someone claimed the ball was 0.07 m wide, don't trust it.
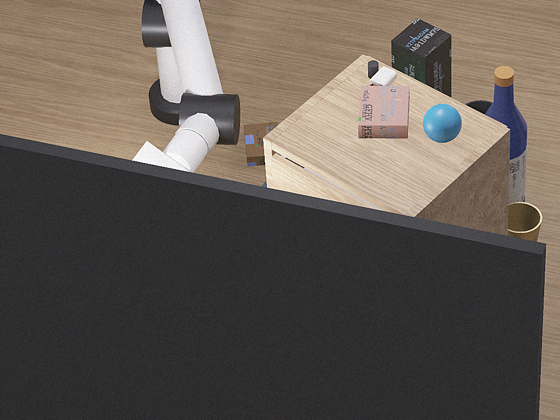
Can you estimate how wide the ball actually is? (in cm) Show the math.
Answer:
Distance ≈ 329.6 cm
Edge pixels: (423, 123), (461, 123)
Apparent size = 461 - 423 = 38 px
Focal length ≈ 2280 px
Real size = distance * apparent size / focal length = 329.6 * 38 / 2280 = 5.5 cm
